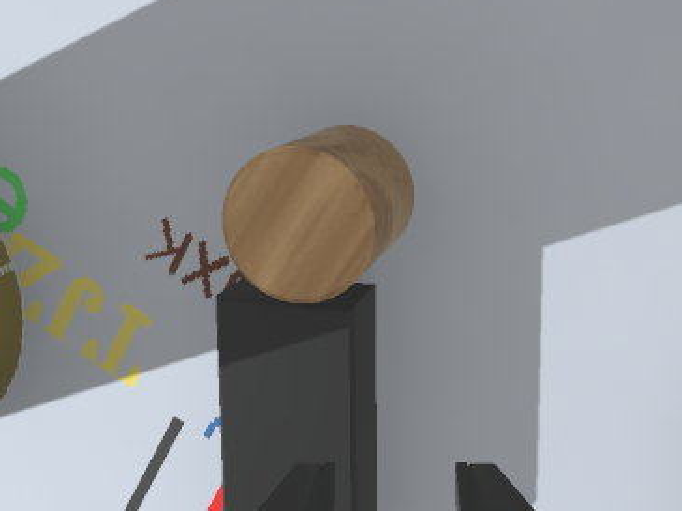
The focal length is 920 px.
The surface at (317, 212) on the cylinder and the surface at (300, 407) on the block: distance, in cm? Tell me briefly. ~4.4 centimetres
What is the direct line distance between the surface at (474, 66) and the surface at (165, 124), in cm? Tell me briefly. ~6.4 centimetres
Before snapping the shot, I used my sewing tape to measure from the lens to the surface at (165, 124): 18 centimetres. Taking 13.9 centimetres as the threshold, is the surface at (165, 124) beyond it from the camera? yes
